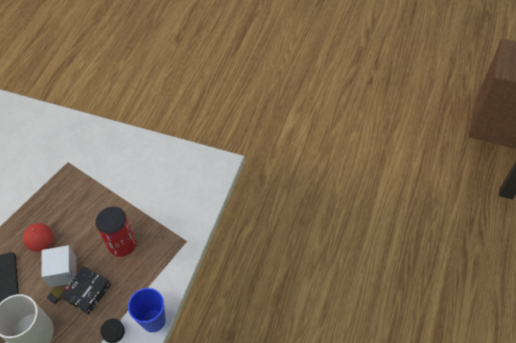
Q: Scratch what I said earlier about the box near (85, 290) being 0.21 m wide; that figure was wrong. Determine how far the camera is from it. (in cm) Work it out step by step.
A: True size ≈ 7.6 cm
Edges: (72, 279), (99, 299)
Apparent size = √((99 - 72)² + (299 - 279)²) = 34 px
Focal length ≈ 600 px
Depth = focal length × true size / apparent size = 600 × 7.6 / 34 = 134.1 cm
